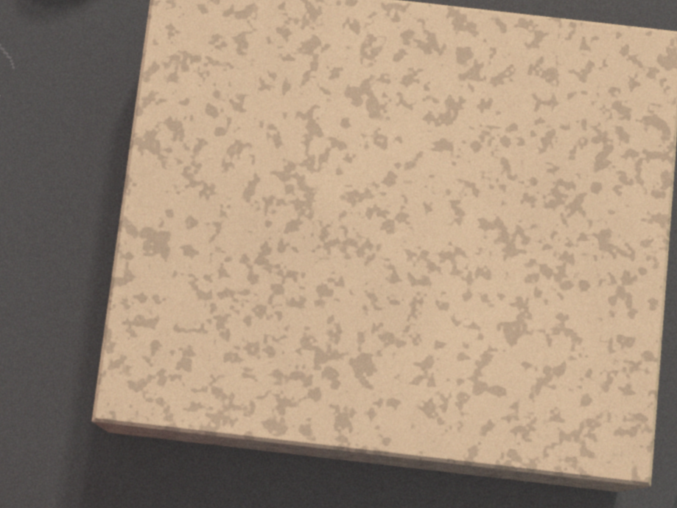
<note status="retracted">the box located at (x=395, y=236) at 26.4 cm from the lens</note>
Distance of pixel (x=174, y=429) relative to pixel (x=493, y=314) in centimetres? Somewhere around 7.5 cm.
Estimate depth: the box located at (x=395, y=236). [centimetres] 35.5 cm, roughly.
